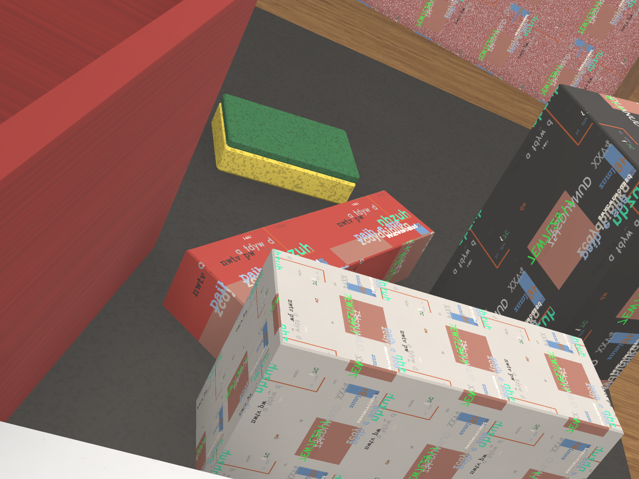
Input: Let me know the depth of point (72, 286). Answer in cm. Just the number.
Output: 41.3
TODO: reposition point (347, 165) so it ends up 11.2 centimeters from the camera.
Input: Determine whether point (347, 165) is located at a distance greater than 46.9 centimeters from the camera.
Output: yes
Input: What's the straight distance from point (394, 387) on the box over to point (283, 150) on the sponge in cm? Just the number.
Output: 28.6
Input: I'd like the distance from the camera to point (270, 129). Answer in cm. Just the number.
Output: 67.2
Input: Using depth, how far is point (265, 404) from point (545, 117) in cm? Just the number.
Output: 23
